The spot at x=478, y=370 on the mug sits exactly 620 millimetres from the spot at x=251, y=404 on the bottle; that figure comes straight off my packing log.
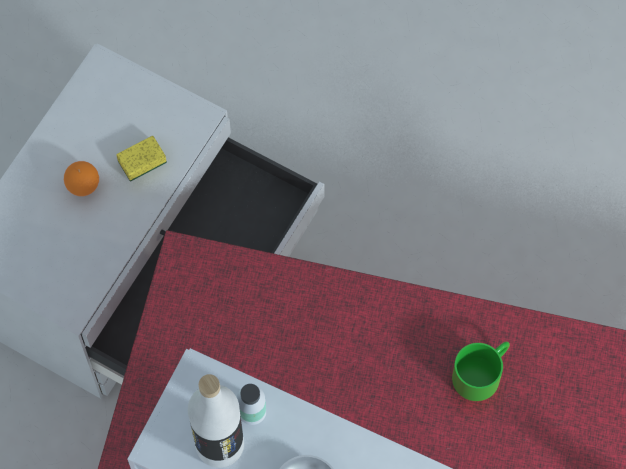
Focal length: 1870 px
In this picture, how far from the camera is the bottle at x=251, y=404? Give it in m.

2.46

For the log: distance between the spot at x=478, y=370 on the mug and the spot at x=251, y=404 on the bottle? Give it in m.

0.62

